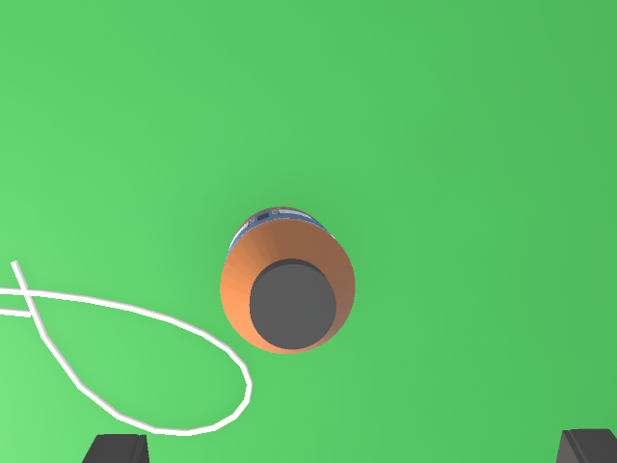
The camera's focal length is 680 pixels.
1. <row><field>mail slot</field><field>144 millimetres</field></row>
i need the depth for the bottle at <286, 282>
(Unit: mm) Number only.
232
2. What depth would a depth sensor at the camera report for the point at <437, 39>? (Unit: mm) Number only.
338
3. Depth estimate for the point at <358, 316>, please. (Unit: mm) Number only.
351
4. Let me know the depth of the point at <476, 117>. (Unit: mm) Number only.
344
